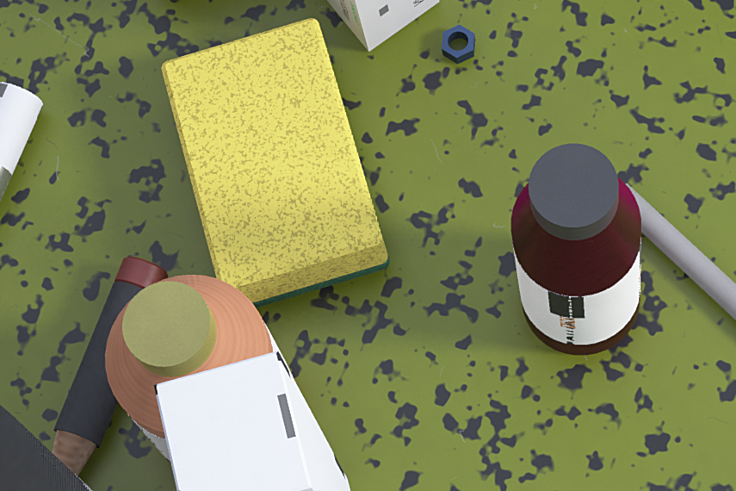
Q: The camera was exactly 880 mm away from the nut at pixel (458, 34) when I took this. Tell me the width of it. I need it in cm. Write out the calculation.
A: Depth = 88.0 cm (given)
Opposite edges: (442, 43), (474, 43)
Size in the image = 474 − 442 = 32 px
Focal length ≈ 2170 px
Real size = depth × size in the image / focal length = 88.0 × 32 / 2170 = 1.3 cm
